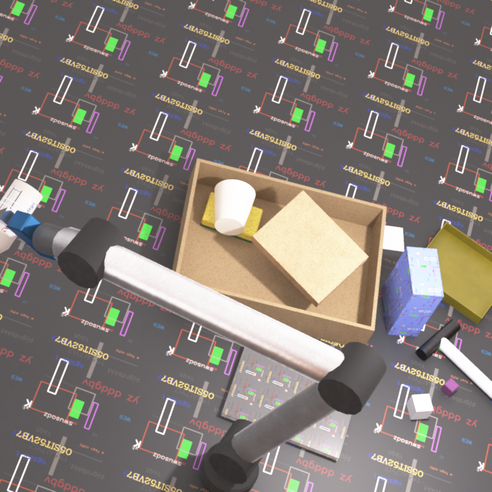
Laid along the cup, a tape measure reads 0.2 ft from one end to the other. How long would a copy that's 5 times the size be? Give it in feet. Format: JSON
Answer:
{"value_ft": 1}
